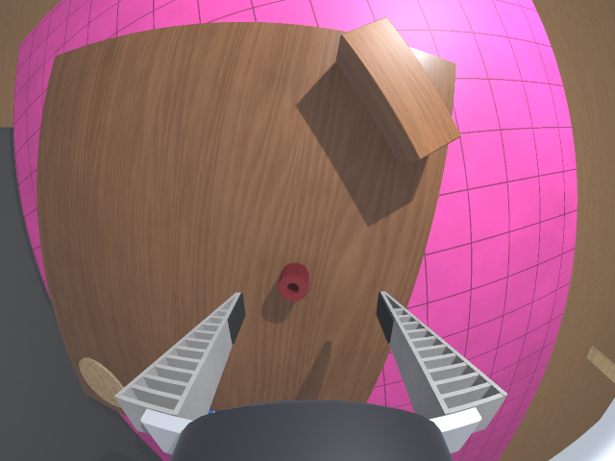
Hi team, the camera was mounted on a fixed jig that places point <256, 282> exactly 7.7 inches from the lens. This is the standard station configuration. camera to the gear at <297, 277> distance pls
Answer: 6.6 inches
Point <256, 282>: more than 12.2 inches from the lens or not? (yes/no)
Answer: no
